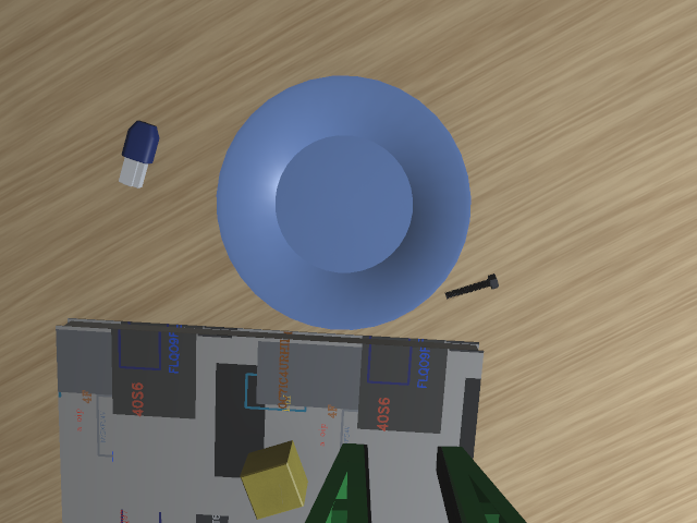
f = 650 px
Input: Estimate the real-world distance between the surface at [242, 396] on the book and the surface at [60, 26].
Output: about 0.233 m
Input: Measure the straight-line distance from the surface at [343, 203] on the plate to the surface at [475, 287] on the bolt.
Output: about 0.091 m
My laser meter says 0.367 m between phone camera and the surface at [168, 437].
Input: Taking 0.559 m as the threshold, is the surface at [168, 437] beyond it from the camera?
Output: no
